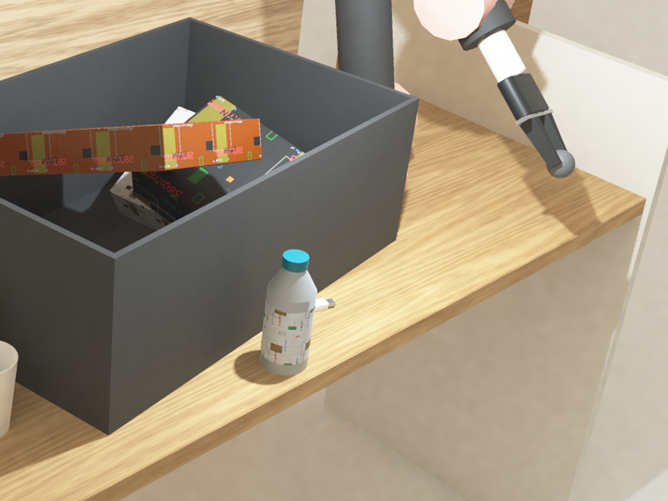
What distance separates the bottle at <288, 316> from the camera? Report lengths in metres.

1.4 meters.

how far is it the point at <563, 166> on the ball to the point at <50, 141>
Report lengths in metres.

0.7 meters.

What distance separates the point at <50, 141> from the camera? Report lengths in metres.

1.4 meters.

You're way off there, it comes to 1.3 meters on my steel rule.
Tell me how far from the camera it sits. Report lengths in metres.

1.3 meters.

